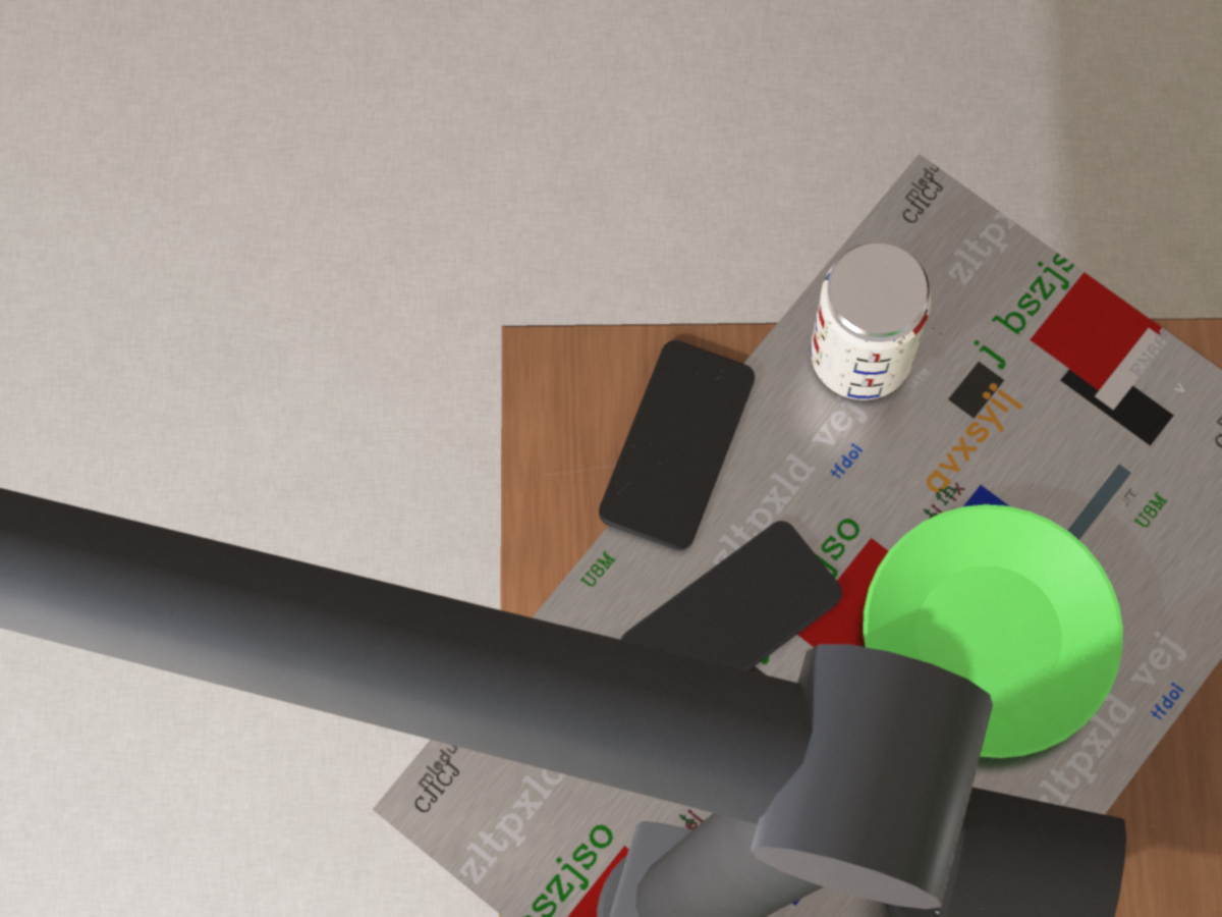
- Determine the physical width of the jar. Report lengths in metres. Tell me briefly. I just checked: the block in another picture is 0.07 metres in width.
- roughly 0.08 metres
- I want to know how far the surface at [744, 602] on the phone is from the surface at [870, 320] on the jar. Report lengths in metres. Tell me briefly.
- Around 0.23 metres, point to point.
